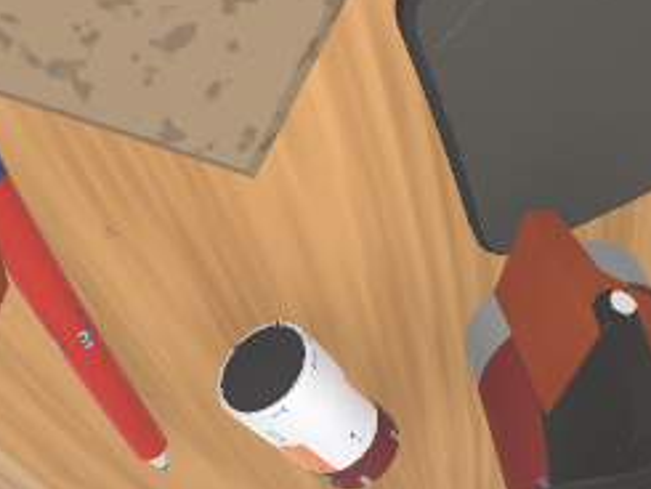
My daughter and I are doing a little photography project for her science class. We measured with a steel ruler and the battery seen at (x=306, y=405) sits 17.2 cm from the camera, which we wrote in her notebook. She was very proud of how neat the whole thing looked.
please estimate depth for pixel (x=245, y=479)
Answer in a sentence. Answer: It's 26.3 cm away.
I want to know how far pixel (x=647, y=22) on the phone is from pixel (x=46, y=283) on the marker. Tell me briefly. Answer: Straight line: 17.1 cm.
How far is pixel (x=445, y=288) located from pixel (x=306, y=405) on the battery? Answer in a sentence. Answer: It comes to 5.7 cm.
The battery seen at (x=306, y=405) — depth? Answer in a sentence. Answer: No need to estimate: it's 17.2 cm.
